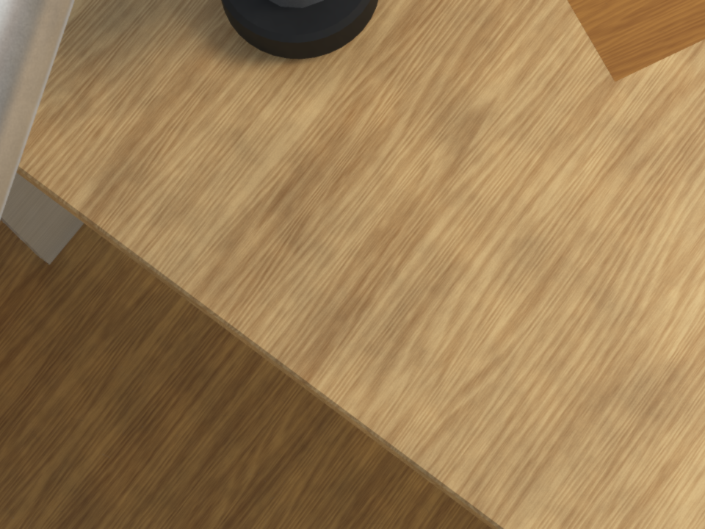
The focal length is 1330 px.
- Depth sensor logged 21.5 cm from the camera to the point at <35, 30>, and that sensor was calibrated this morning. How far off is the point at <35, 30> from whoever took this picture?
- 21.5 cm.
